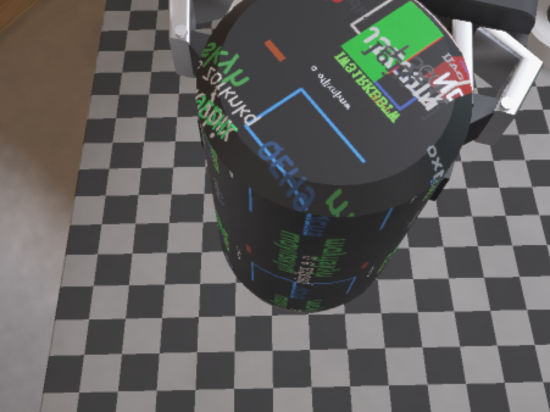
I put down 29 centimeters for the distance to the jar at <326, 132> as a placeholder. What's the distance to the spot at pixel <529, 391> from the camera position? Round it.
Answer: Around 54 centimeters.
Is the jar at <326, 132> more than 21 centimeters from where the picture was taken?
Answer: Nope.
